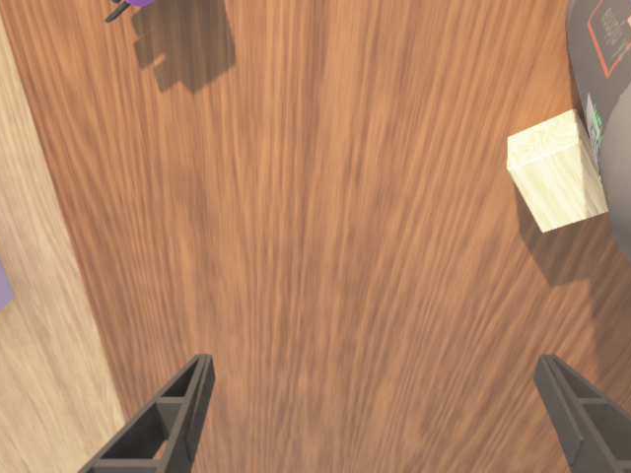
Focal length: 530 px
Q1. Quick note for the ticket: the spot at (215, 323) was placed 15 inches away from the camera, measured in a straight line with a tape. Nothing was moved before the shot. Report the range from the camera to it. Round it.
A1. It's 15 inches away.

